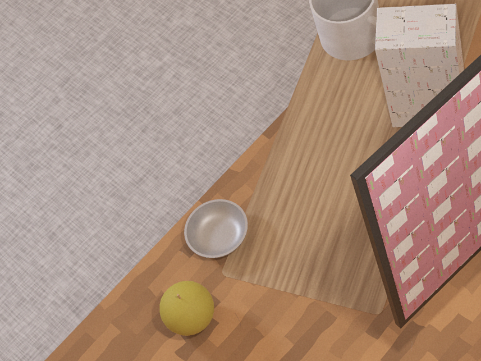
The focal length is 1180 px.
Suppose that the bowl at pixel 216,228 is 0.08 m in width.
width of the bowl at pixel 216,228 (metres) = 0.08
